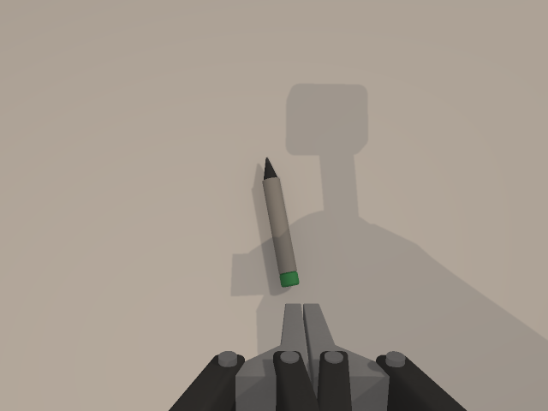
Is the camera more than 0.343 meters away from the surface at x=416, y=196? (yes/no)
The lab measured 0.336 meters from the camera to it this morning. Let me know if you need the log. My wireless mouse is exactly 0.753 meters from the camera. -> No.
